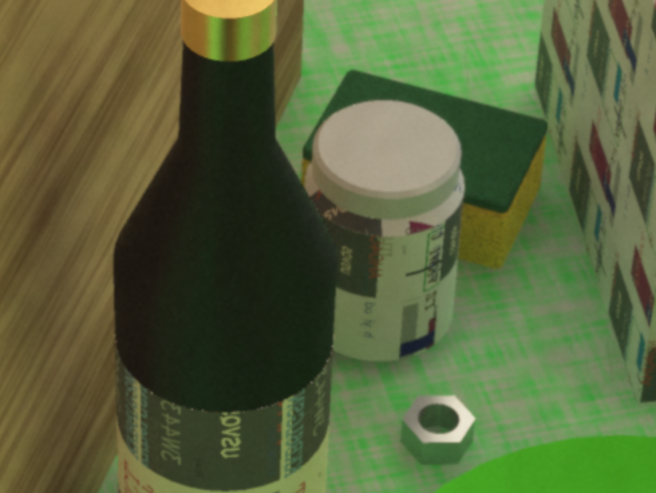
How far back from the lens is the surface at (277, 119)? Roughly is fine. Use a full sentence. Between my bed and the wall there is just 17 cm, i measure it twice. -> The surface at (277, 119) is at a depth of 125 cm.
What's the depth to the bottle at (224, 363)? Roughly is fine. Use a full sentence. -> In camera coordinates, the bottle at (224, 363) has a depth of 90 cm.
